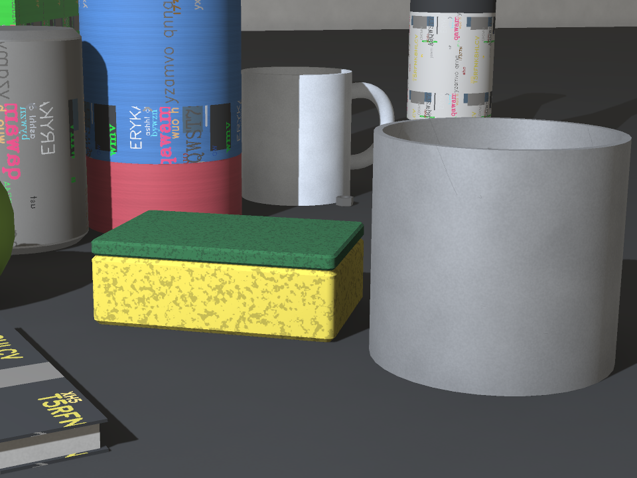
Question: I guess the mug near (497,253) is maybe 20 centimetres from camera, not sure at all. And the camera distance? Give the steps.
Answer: Physical size ≈ 8.7 cm
Opposite edges: (371, 253), (622, 259)
Size in the image = sqrt((622 - 371)^2 + (259 - 253)^2) = 251 px
Focal length ≈ 1110 px
Distance from the camera = focal length * physical size / size in the image = 1110 * 8.7 / 251 = 38.5 cm
